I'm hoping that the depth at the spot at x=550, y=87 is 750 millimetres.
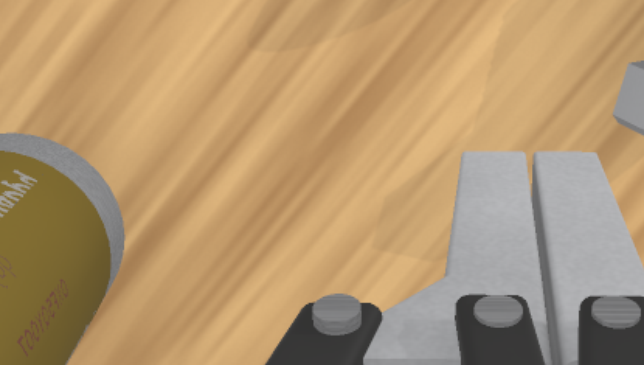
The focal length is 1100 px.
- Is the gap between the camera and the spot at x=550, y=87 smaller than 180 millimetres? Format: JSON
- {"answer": false}
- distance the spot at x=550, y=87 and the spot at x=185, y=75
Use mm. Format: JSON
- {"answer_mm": 85}
